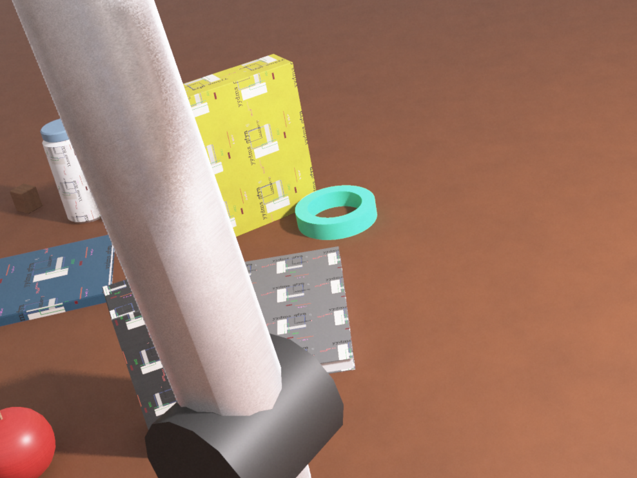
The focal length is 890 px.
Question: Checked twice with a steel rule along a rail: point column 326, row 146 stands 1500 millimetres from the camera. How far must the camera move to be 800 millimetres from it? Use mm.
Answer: 700 millimetres.

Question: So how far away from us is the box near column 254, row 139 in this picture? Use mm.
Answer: 1232 millimetres.

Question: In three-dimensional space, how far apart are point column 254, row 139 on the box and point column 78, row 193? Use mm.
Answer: 315 millimetres.

